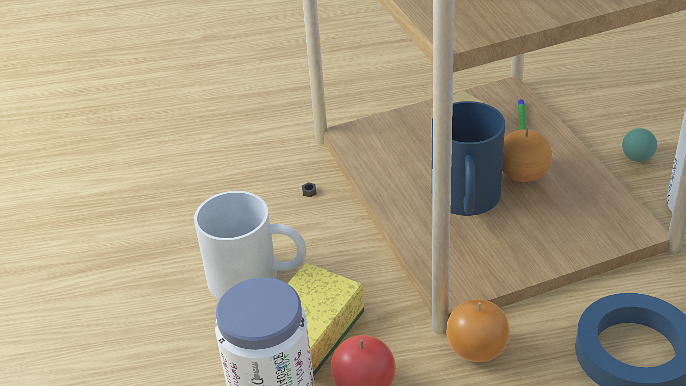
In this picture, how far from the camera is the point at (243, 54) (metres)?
1.395 m.
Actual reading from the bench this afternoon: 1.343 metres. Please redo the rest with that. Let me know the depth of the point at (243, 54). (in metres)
1.343 m.
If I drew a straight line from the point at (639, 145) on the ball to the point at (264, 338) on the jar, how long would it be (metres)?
0.543 m.
